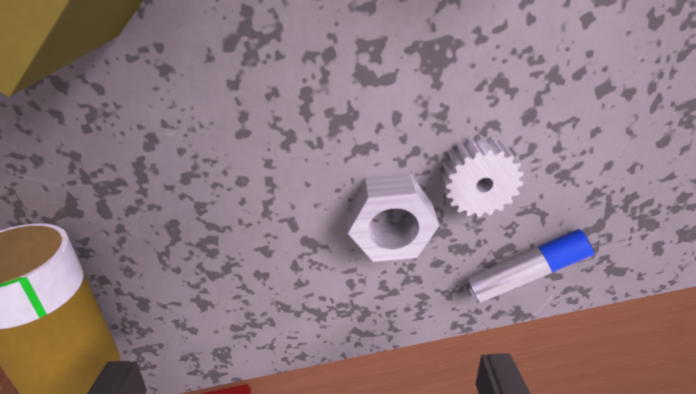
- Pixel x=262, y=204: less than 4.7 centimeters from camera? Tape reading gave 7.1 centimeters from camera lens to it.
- No.
